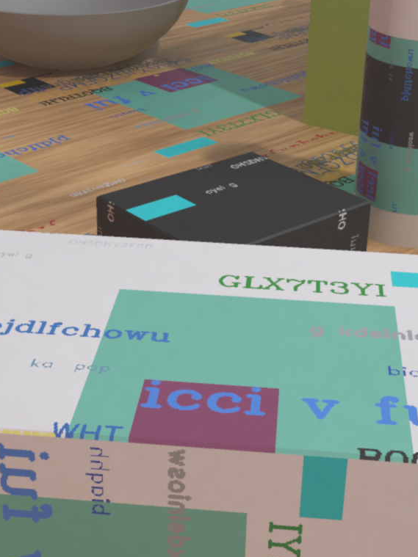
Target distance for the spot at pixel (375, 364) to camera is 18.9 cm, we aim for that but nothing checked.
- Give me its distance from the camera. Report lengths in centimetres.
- 23.8 cm
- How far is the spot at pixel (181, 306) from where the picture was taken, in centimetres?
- 26 cm
